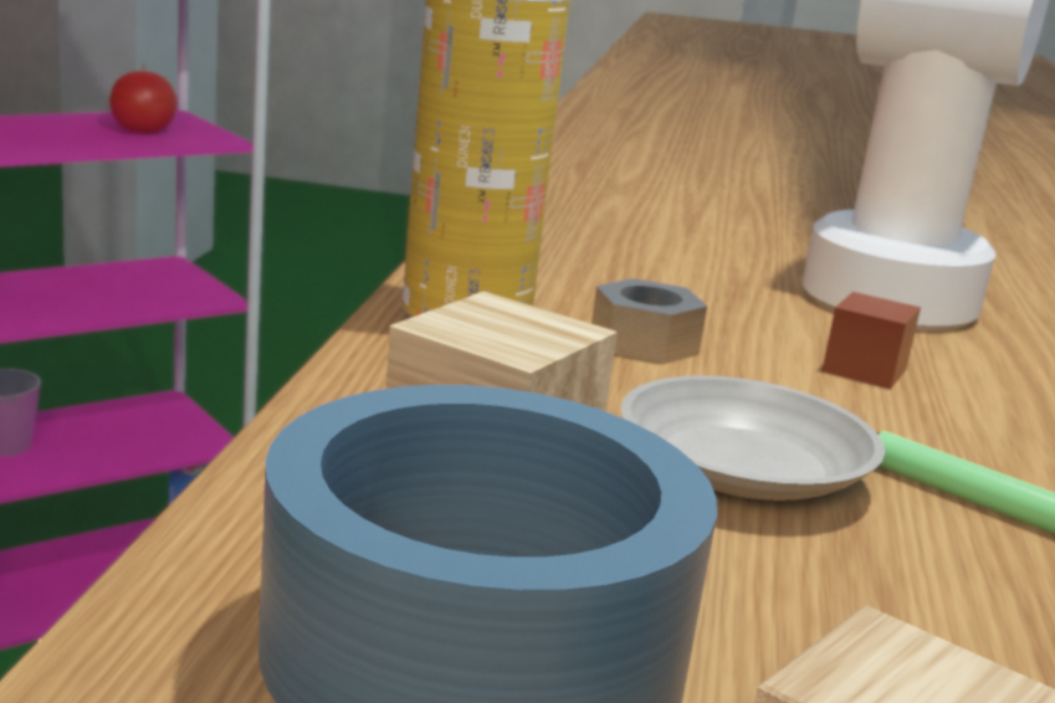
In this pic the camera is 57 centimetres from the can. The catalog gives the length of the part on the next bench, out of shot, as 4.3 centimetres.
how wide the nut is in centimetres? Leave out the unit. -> 5
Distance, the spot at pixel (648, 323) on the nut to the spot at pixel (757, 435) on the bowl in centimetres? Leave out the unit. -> 9
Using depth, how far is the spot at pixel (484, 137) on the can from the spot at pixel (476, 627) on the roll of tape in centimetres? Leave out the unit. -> 32
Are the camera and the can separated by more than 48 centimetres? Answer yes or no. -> yes
